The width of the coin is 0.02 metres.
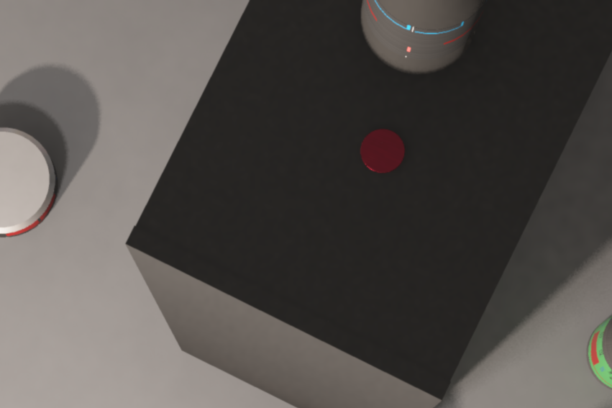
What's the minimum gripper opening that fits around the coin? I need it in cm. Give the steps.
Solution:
Physical span ≈ 2.0 cm (from the question)
No estimate is needed, so the answer is 2.0 cm.
